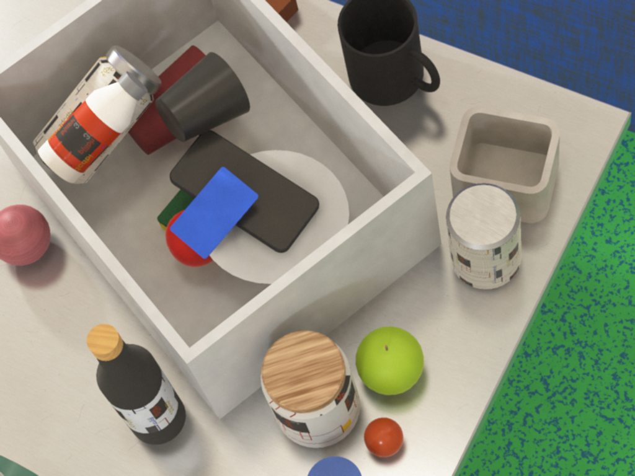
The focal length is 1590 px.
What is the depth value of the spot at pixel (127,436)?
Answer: ~5.4ft
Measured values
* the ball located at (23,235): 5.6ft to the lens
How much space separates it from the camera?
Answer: 5.6ft
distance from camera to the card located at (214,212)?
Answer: ~5.4ft
